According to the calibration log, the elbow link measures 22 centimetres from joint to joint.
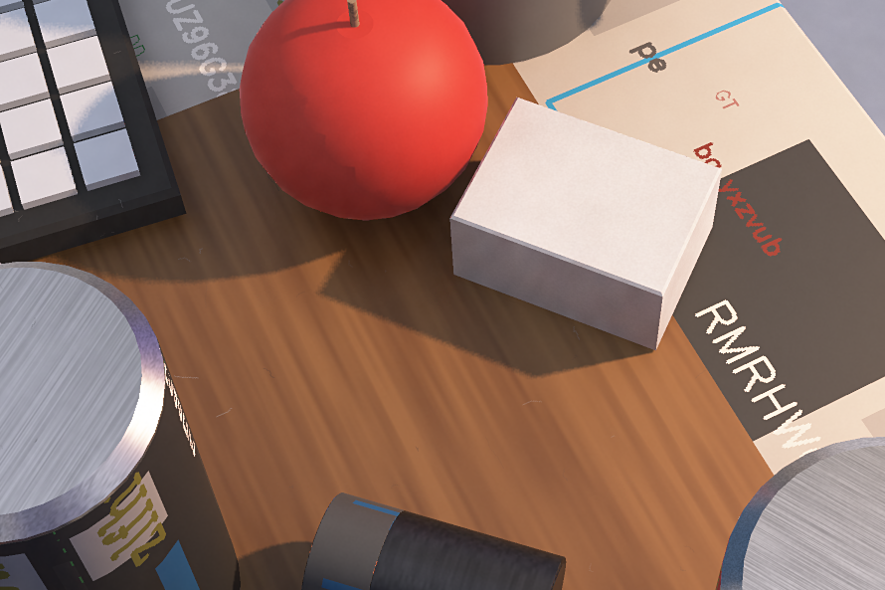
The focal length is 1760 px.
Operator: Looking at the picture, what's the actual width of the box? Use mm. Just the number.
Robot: 68
